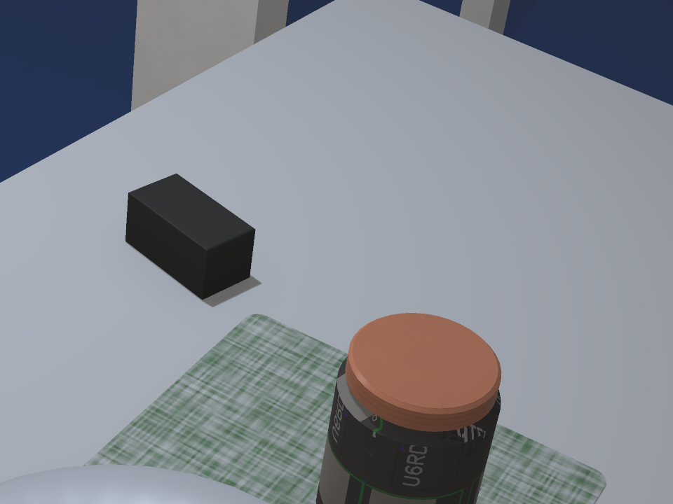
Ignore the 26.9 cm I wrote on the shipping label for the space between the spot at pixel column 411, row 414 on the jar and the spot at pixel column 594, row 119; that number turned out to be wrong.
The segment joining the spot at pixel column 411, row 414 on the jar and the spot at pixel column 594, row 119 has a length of 53.3 cm.
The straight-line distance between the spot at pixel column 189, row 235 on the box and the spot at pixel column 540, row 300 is 23.3 cm.
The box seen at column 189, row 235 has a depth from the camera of 91.7 cm.
